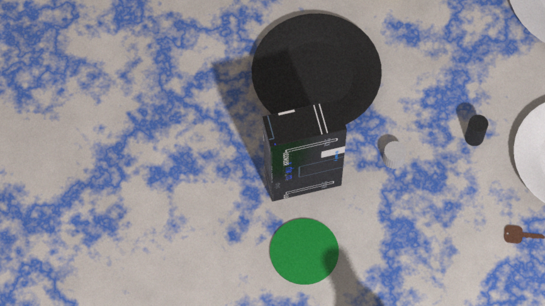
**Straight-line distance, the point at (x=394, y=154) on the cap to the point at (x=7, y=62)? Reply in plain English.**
That's roughly 1.7 feet.

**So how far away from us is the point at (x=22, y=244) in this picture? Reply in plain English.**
The point at (x=22, y=244) sits about 5.8 feet away.

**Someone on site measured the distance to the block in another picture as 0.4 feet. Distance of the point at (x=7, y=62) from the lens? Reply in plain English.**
6.1 feet.

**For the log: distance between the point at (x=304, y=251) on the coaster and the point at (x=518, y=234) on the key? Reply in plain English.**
About 0.9 feet apart.

